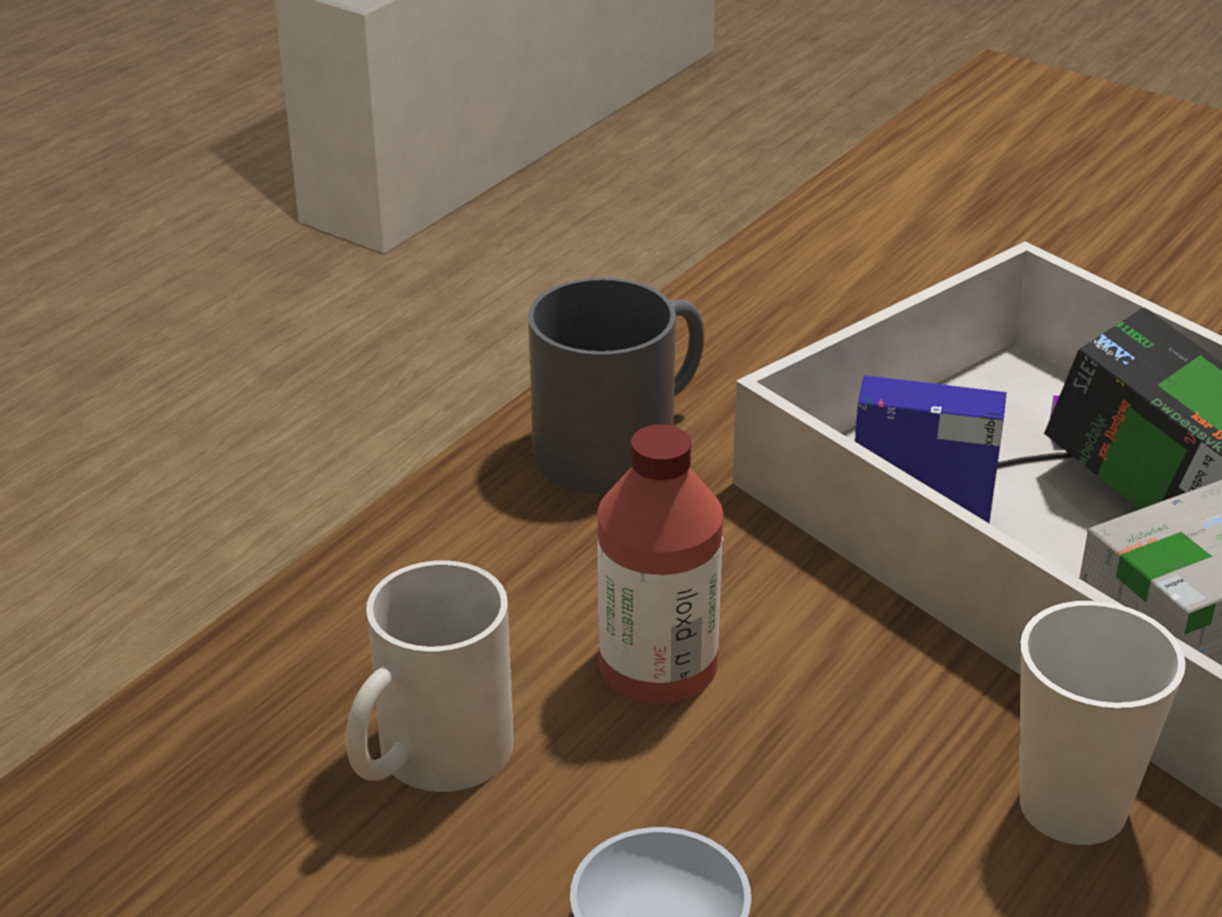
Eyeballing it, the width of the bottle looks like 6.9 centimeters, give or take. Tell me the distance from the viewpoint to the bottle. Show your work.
True size ≈ 6.3 cm
Edge pixels: (598, 564), (720, 564)
Size in the image = 720 − 598 = 122 px
Focal length ≈ 1930 px
Distance from the camera = focal length × true size ÷ size in the image = 1930 × 6.3 ÷ 122 = 99.7 cm
